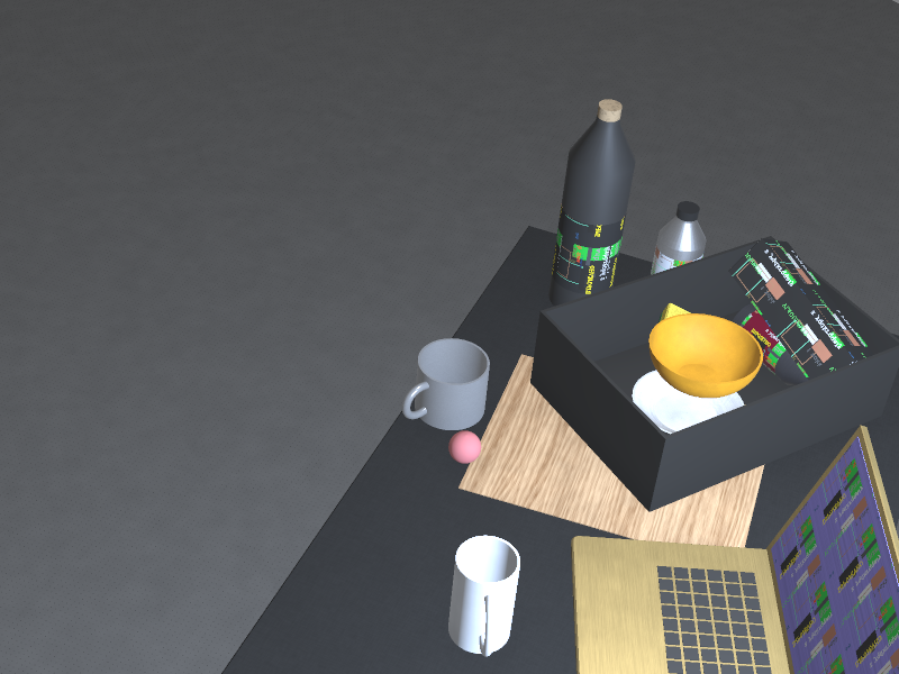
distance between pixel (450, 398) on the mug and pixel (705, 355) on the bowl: 33 cm.
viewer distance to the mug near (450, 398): 177 cm.
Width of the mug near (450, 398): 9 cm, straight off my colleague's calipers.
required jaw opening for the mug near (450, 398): 9 cm.
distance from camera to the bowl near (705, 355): 182 cm.
